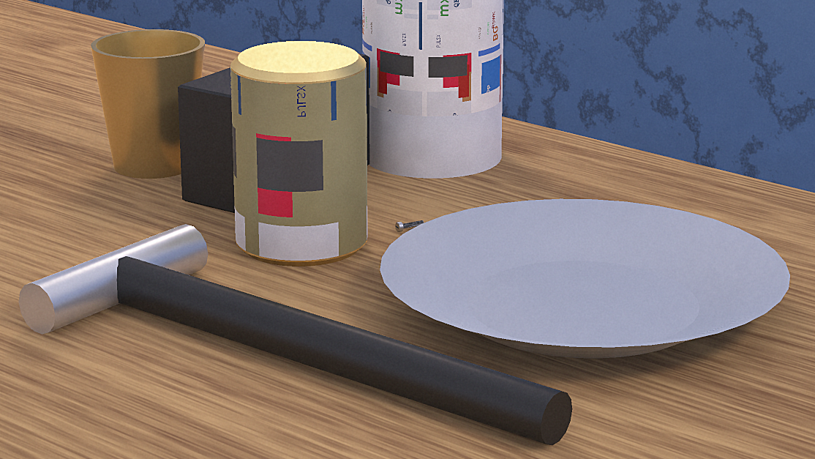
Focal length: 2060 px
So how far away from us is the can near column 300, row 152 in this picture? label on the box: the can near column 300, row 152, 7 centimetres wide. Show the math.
Actual size = 7.0 cm (given)
Opposite edges: (233, 154), (366, 153)
Apparent size = √((366 - 233)² + (154 - 153)²) = 133 px
Distance = focal length · actual size / apparent size = 2060 · 7.0 / 133 = 108.4 cm
